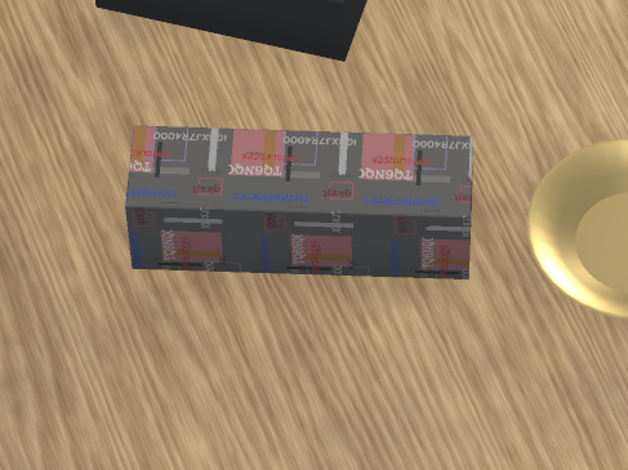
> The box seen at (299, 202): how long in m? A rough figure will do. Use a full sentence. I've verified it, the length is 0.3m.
The true length of the box seen at (299, 202), not its pixel size, is 0.3m.
